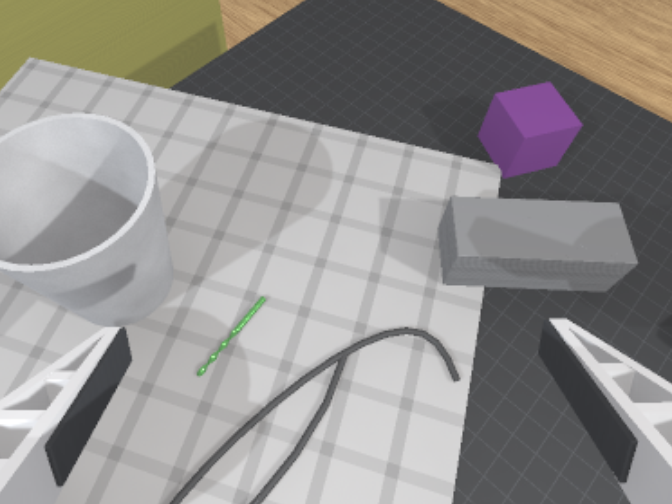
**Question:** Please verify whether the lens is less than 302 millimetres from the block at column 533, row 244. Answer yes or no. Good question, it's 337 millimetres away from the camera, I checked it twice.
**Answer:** no

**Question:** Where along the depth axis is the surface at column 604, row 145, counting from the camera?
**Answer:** 443 millimetres

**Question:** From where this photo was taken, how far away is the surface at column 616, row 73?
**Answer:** 1567 millimetres

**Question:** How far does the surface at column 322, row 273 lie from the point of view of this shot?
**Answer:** 368 millimetres

